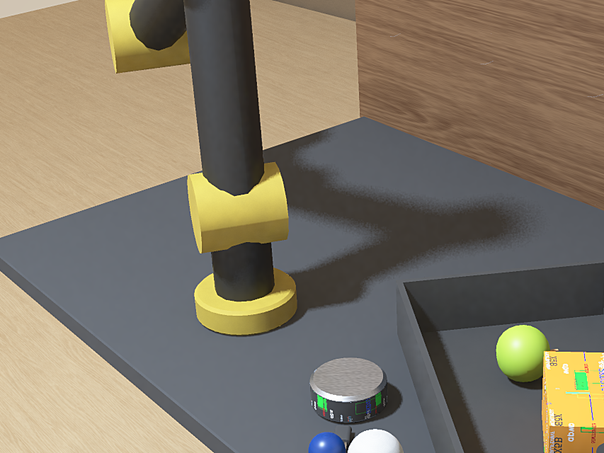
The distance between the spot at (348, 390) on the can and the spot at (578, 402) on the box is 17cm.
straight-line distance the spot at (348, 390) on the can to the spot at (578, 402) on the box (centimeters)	17
